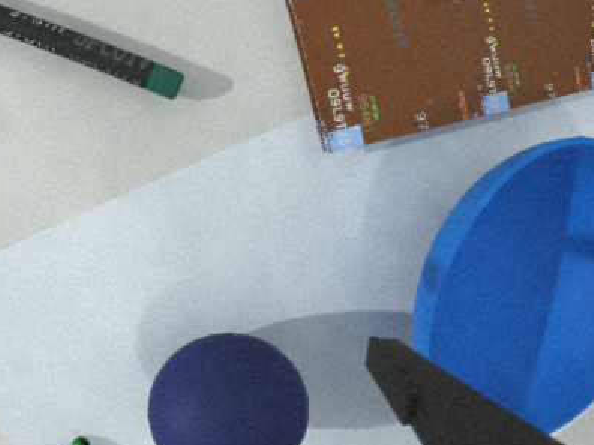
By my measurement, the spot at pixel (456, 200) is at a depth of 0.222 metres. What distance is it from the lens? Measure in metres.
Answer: 0.222 metres
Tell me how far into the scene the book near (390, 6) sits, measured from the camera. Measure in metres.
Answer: 0.185 metres
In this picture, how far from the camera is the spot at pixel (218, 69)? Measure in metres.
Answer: 0.188 metres
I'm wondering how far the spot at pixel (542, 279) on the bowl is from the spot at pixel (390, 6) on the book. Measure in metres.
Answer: 0.164 metres
